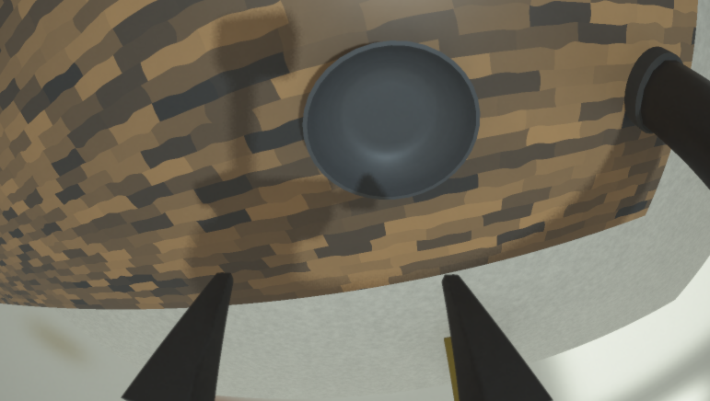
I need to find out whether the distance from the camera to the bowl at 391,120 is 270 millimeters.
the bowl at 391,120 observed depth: 233 millimeters
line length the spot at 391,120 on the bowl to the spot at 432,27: 77 millimeters
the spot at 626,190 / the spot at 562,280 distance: 2404 millimeters
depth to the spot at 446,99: 216 millimeters
